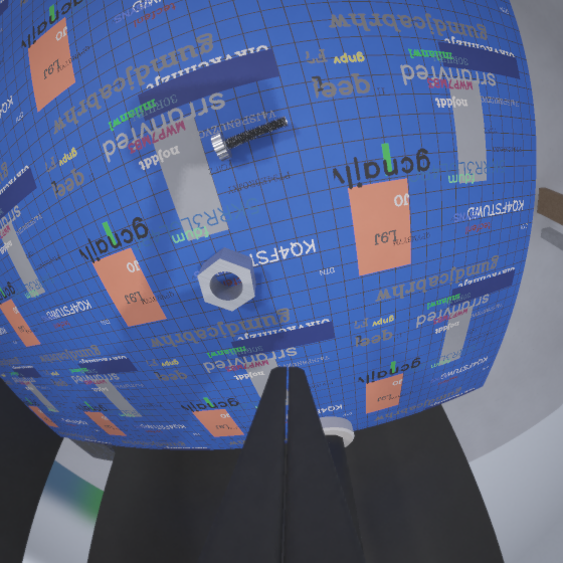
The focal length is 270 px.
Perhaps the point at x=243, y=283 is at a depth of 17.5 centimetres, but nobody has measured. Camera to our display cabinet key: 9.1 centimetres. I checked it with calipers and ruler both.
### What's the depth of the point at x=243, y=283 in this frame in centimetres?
18.8cm.

